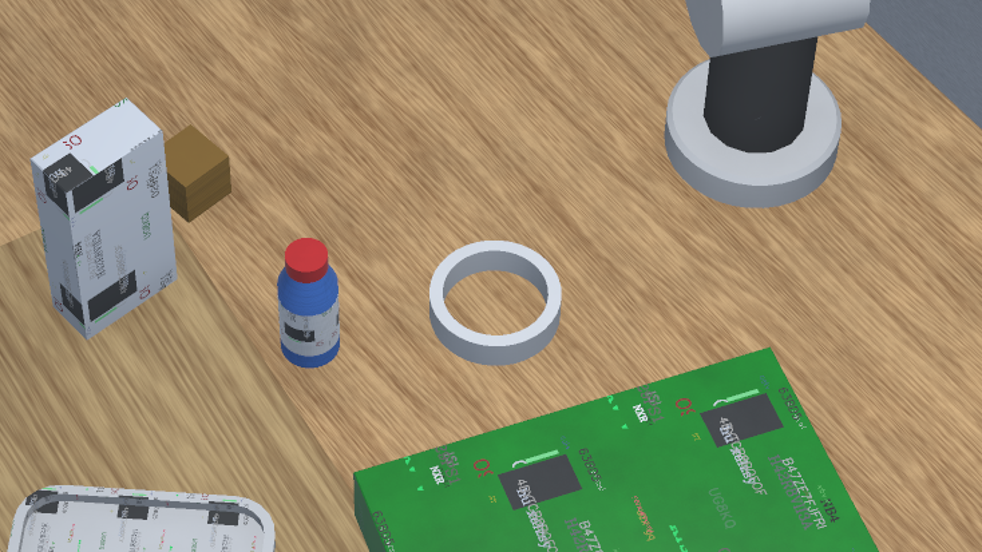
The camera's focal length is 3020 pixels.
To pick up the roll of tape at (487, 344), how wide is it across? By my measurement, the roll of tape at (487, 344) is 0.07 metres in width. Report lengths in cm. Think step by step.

Actual size ≈ 7.0 cm, as given
There's nothing to calculate: the width is 7.0 cm.
